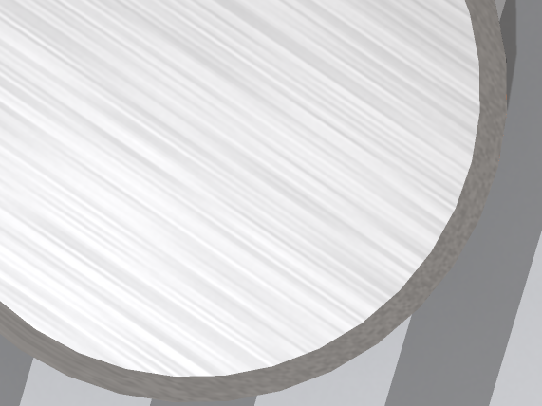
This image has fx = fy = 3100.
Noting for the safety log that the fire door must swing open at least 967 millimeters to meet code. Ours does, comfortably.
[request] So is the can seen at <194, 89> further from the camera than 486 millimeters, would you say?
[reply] nope
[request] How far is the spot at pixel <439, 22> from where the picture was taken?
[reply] about 416 millimeters
